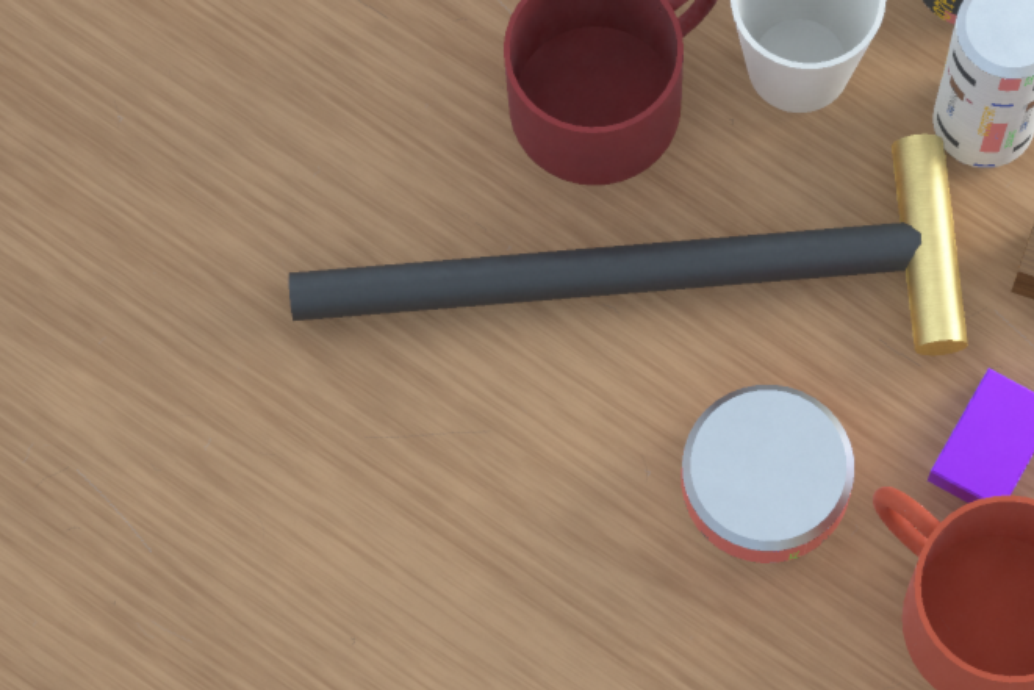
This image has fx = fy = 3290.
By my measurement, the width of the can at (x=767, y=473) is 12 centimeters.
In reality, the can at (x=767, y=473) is 12 centimeters wide.
